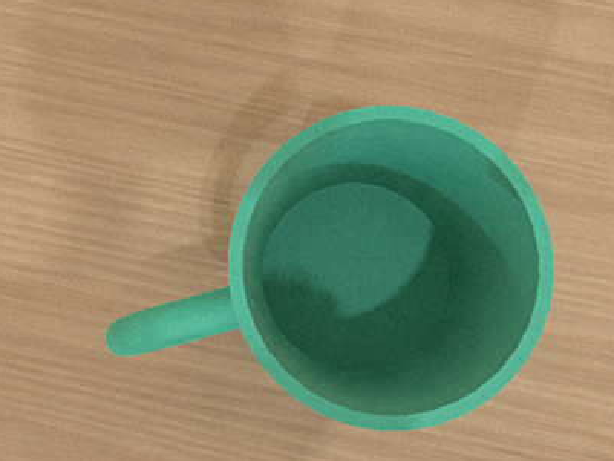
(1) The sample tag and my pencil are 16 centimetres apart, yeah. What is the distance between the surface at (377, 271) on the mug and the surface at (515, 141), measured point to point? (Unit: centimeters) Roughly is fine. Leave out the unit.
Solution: 7
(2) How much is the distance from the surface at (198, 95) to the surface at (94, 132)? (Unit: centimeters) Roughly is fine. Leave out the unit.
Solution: 4
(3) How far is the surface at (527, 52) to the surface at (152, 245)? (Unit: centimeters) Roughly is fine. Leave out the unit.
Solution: 14
